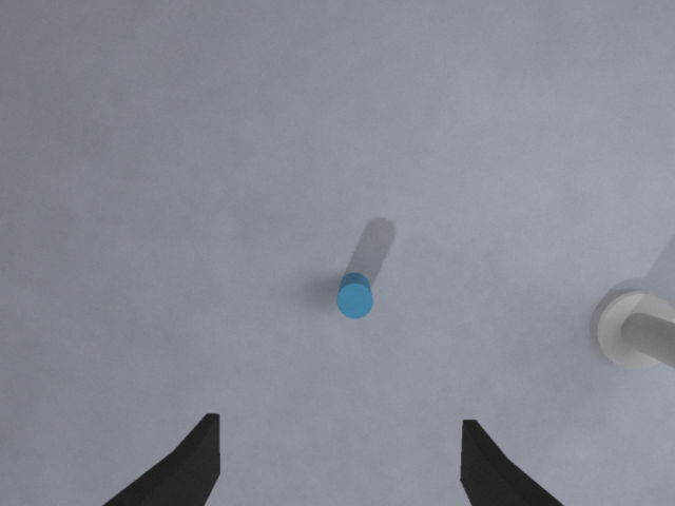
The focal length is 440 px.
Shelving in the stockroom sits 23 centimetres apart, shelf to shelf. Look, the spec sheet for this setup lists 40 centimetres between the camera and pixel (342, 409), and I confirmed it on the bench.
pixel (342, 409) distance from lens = 40 centimetres.
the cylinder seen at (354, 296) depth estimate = 32.7 centimetres.
